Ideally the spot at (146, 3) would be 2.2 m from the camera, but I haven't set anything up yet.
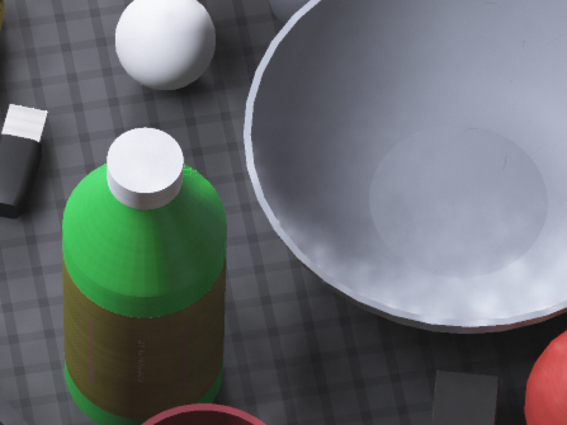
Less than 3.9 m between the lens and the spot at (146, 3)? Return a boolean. true
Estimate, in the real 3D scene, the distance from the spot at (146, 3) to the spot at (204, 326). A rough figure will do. Around 0.2 m.
